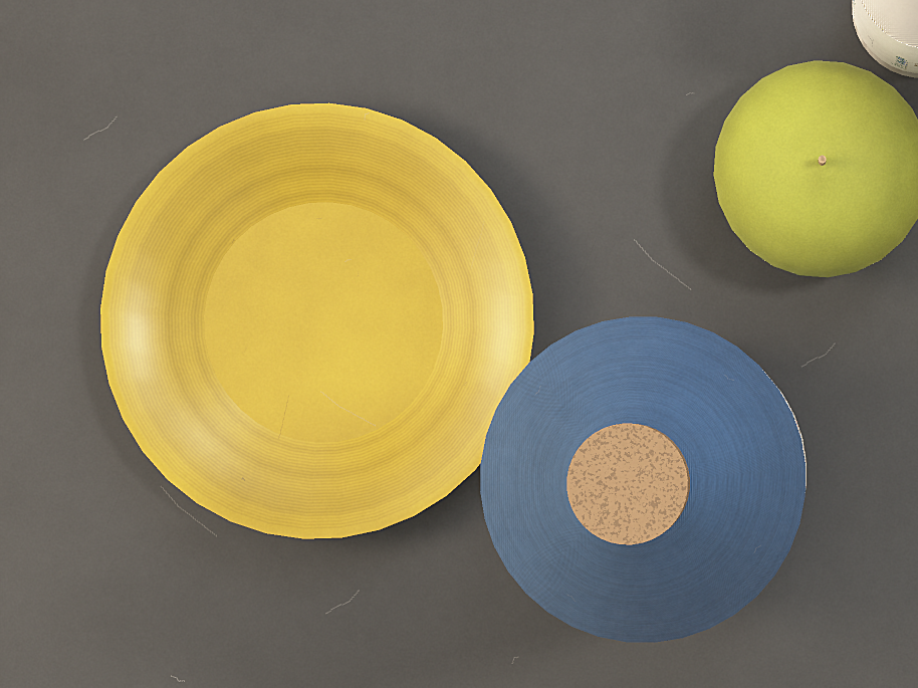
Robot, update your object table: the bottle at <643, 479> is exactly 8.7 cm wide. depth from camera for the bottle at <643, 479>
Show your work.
Actual span = 8.7 cm (as stated)
Endpoints: (519, 373), (765, 585)
Span in the image = √((765 - 519)² + (585 - 373)²) = 325 px
Focal length ≈ 3460 px
Depth = focal length × actual span / span in the image = 3460 × 8.7 / 325 = 92.6 cm
